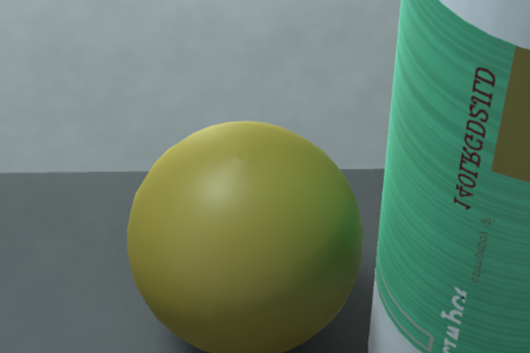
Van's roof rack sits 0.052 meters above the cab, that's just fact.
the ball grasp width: 0.068 meters
